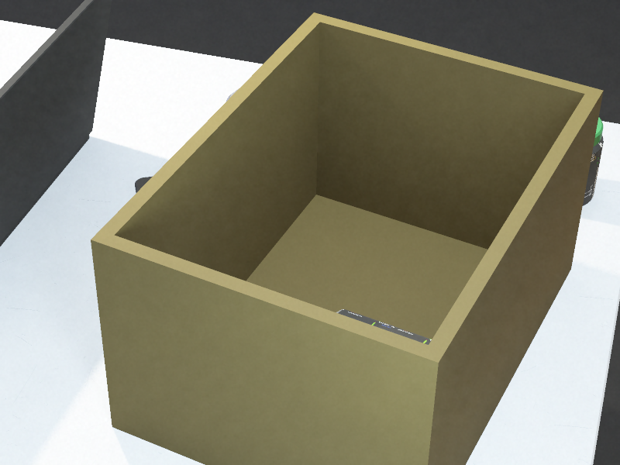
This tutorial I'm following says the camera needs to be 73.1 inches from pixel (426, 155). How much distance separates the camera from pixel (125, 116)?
About 63.2 inches.
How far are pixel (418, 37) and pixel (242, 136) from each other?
Around 70.1 inches.
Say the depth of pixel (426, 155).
That's 54.7 inches.
